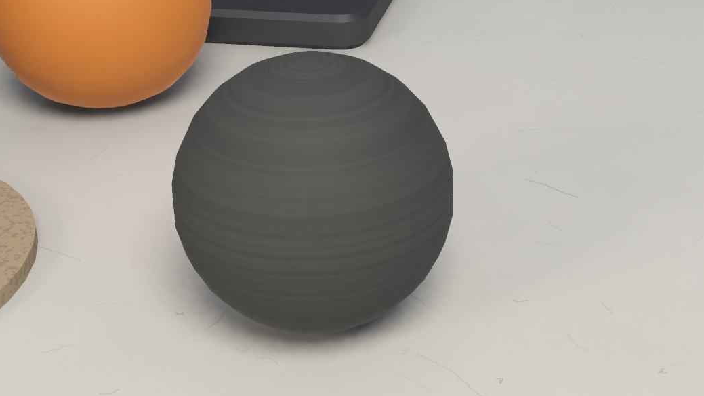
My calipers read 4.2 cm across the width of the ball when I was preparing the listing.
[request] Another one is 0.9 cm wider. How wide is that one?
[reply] 5.1 cm
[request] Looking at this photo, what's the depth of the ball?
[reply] approx. 17.6 cm
